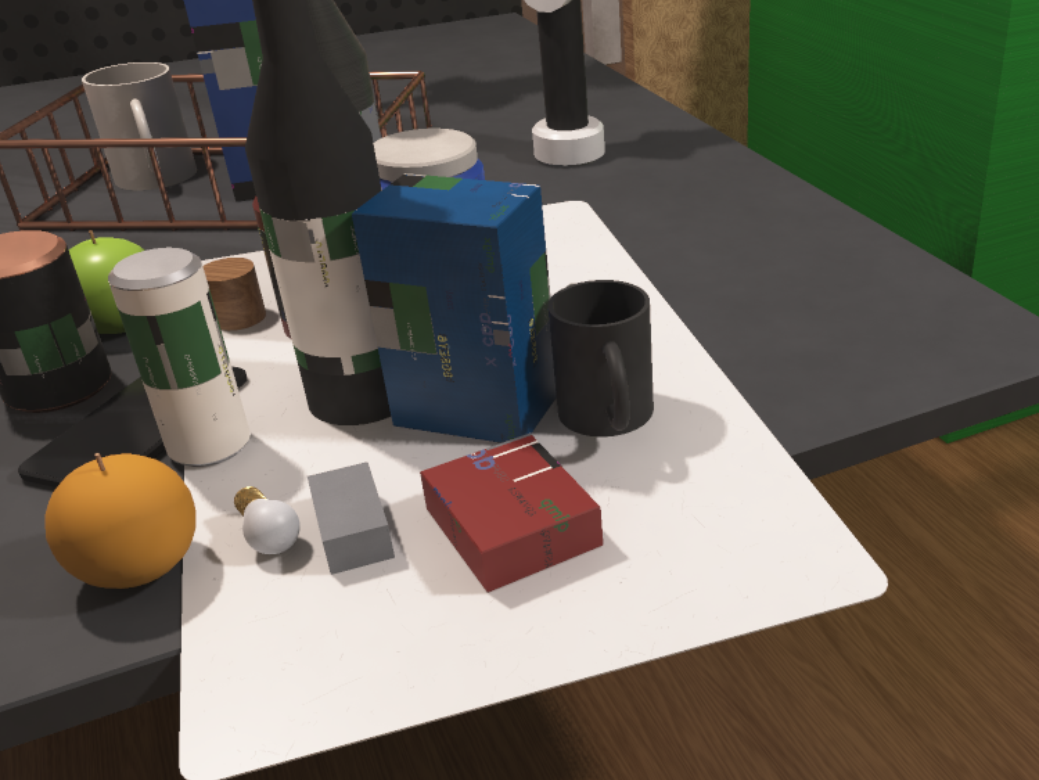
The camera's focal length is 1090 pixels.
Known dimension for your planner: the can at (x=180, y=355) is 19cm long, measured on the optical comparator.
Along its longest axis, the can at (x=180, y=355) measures 19cm.
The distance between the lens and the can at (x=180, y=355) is 90cm.
